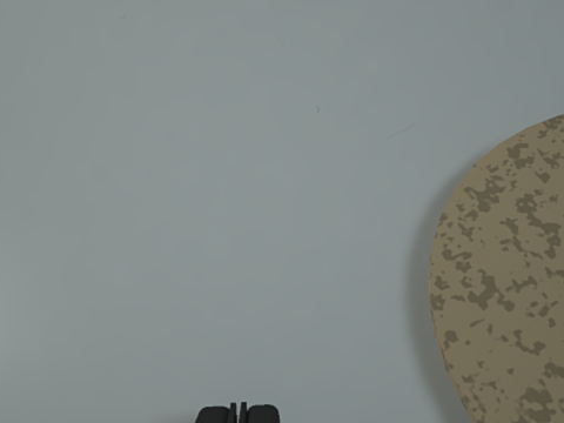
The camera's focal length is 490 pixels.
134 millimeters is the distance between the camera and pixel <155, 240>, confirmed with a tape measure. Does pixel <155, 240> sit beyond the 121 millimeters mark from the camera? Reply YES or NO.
YES

